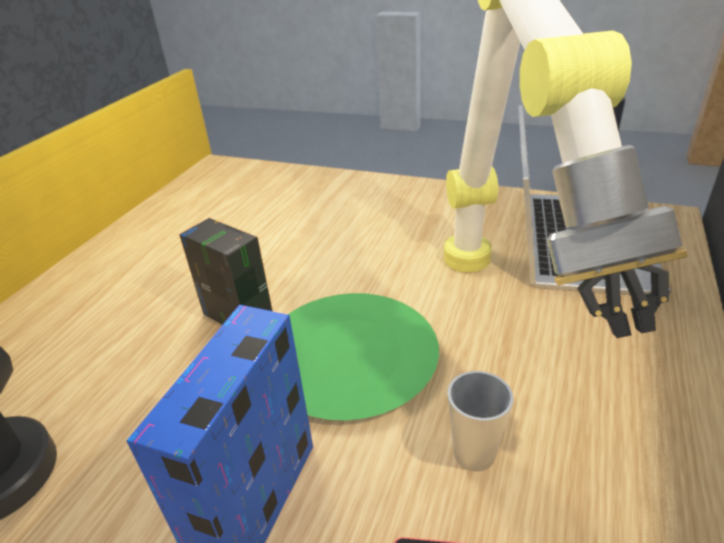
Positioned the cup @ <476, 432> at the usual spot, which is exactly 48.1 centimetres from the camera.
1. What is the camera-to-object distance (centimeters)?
48.1 centimetres
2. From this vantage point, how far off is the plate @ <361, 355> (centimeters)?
65.9 centimetres
